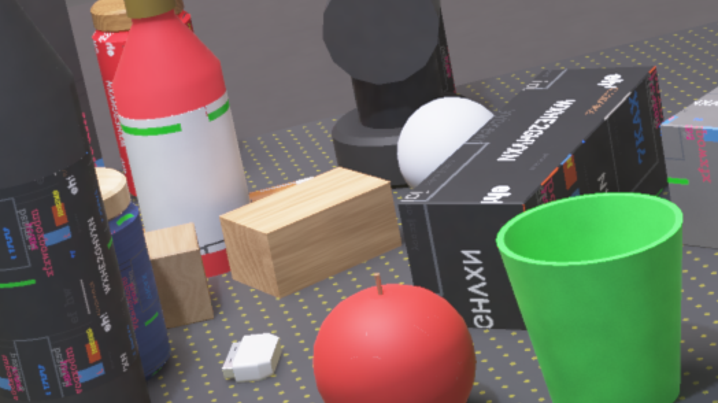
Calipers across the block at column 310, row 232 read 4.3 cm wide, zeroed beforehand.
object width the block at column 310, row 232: 4.3 cm
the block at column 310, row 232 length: 7.6 cm
